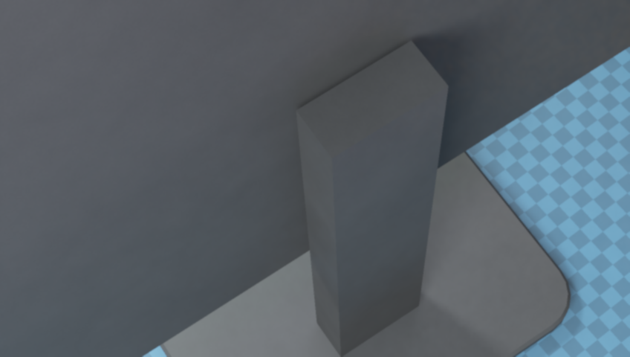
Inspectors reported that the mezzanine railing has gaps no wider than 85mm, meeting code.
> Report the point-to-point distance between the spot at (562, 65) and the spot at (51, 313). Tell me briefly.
Close to 286mm.
